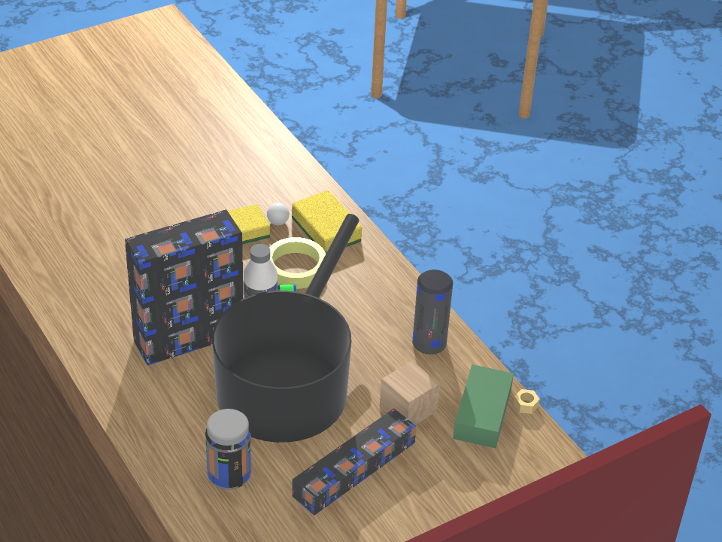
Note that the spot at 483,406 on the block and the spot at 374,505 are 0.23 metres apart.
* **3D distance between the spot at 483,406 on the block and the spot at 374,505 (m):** 0.23
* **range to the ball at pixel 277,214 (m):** 2.55
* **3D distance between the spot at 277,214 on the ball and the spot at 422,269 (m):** 0.96
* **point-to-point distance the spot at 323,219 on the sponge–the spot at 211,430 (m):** 0.57
